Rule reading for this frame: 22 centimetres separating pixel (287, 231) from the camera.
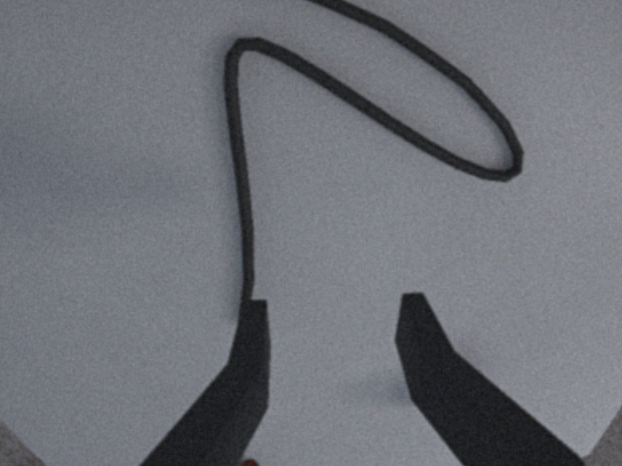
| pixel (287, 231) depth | 22 centimetres. |
